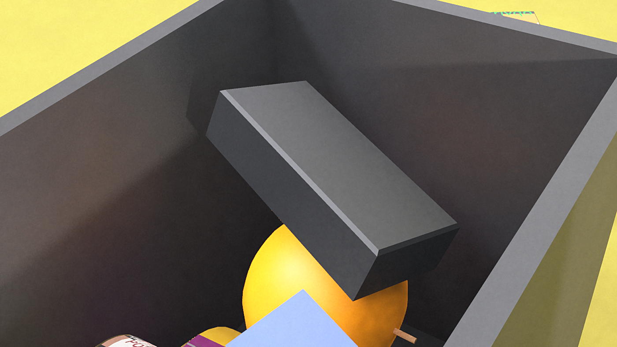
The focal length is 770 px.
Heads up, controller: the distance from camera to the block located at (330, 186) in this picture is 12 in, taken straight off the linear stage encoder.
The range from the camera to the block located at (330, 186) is 12 in.
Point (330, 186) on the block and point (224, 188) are 5 in apart.
